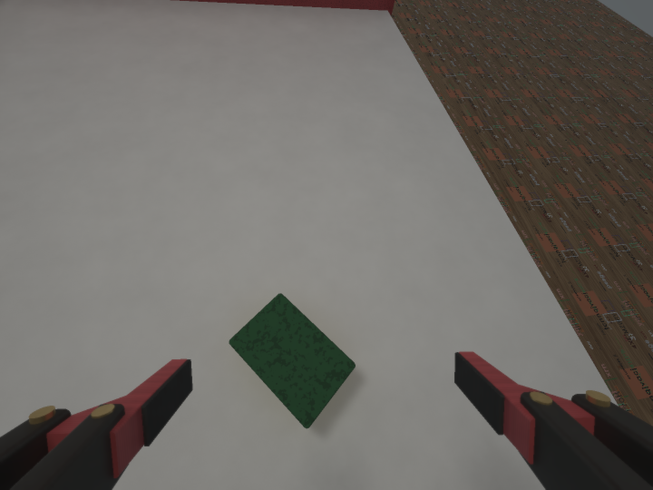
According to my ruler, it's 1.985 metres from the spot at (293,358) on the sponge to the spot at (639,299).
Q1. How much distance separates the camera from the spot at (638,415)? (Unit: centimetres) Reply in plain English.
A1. 107.2 cm from the camera.

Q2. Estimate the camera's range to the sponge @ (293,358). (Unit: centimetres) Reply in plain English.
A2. The depth is 21 cm.

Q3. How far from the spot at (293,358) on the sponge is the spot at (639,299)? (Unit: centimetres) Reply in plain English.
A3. Straight line: 198.5 cm.

